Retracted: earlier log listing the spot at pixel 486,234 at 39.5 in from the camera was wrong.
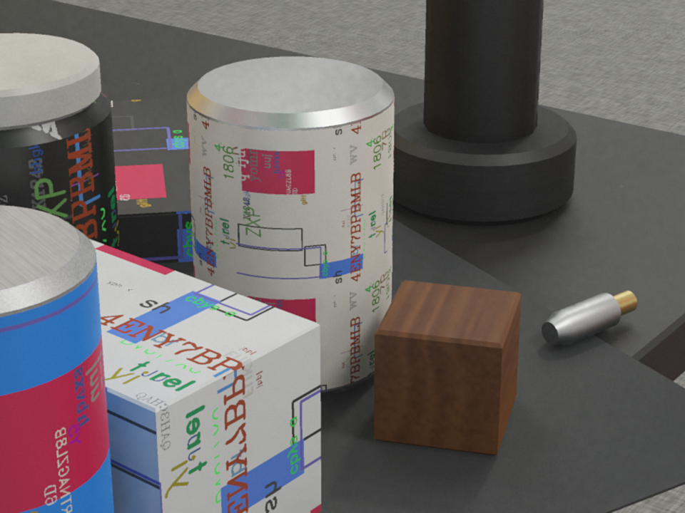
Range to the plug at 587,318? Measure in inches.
Approx. 24.2 in.
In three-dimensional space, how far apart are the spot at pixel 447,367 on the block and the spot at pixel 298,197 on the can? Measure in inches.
Approx. 3 in.
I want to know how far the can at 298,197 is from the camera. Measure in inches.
Approx. 21.3 in.
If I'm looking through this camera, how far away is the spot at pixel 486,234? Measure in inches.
Approx. 28.4 in.
